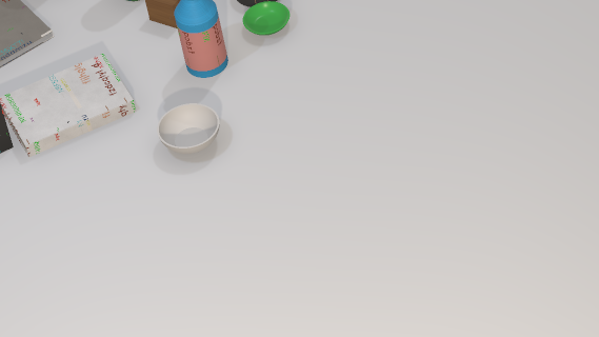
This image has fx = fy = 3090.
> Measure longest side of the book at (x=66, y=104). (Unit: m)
close to 0.19 meters
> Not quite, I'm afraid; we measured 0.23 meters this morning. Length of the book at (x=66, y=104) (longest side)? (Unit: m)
0.23 meters end to end.
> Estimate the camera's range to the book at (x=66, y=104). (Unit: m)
That's 5.93 meters.
